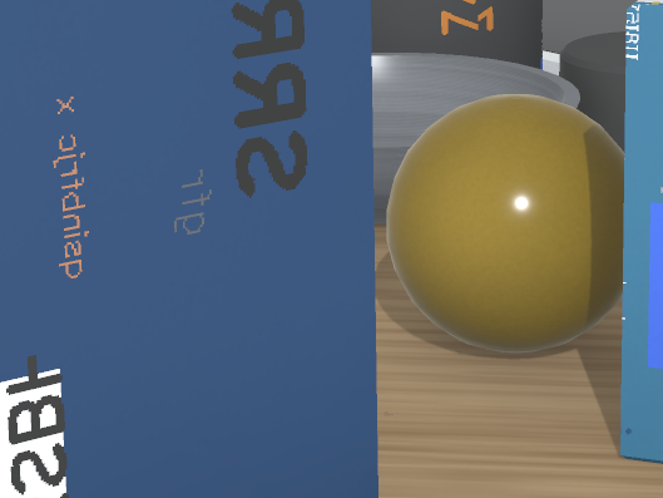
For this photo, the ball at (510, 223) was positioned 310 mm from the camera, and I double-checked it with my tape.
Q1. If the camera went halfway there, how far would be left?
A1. 155 mm.

